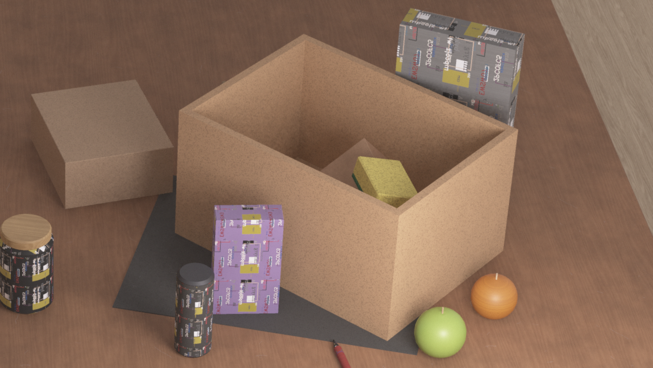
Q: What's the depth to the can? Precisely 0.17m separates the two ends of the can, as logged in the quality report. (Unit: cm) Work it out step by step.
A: True size = 17.0 cm (your figure)
Edges: (192, 357), (195, 263)
Apparent size = sqrt((195 - 192)^2 + (357 - 263)^2) = 94 px
Focal length: about 2490 px
Distance from the camera = focal length * true size / apparent size = 2490 * 17.0 / 94 = 450.3 cm
